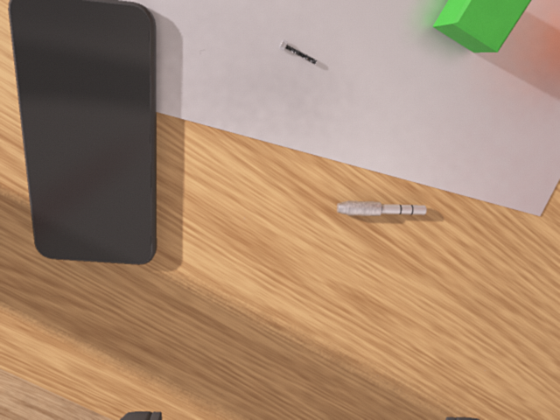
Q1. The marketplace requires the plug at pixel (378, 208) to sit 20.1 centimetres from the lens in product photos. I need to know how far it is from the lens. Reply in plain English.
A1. In camera coordinates, the plug at pixel (378, 208) has a depth of 26.2 centimetres.

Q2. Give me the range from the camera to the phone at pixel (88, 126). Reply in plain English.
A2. The distance from the camera to the phone at pixel (88, 126) is 23.7 centimetres.

